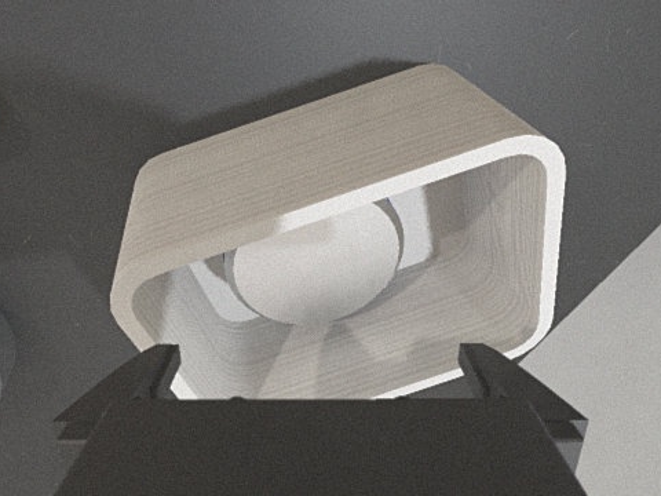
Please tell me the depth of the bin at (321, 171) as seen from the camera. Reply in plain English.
It's roughly 163 mm from the lens.

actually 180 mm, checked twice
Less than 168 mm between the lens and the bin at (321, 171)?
No

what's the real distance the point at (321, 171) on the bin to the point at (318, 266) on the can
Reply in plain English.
71 mm

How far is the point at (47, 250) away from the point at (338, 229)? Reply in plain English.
156 mm

